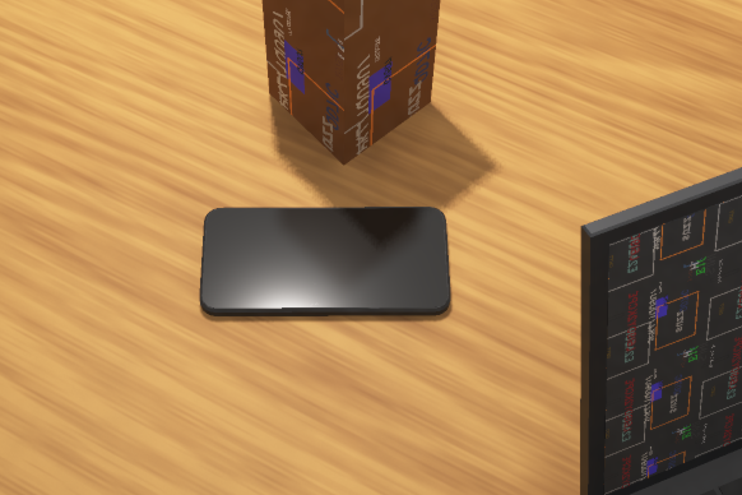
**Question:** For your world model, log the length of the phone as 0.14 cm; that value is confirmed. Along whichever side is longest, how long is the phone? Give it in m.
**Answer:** 0.14 cm can't be right. It looks like about 0.144 m.

